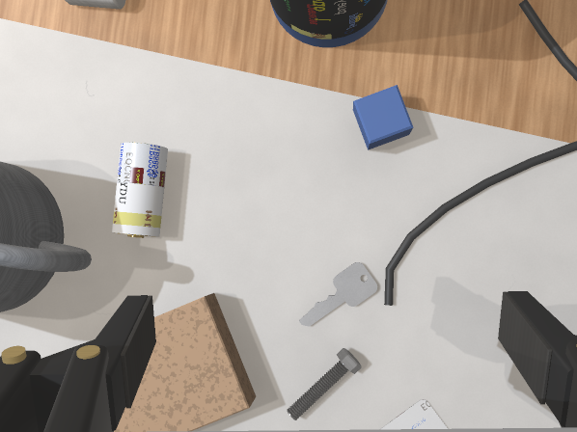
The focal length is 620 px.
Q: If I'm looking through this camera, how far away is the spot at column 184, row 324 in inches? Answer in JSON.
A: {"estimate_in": 13}
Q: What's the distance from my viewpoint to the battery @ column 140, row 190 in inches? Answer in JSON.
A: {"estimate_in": 13}
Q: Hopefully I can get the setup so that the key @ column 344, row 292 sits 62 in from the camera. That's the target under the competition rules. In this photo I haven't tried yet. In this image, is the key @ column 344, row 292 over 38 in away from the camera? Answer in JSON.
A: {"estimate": false}
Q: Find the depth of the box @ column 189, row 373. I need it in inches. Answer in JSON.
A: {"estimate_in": 13}
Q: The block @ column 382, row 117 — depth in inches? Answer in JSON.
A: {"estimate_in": 13}
